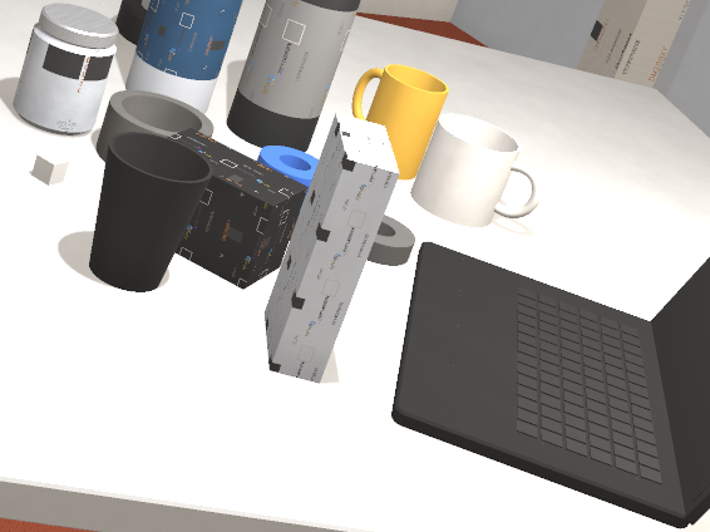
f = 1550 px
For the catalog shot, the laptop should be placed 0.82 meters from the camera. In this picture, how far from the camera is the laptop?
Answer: 1.28 meters
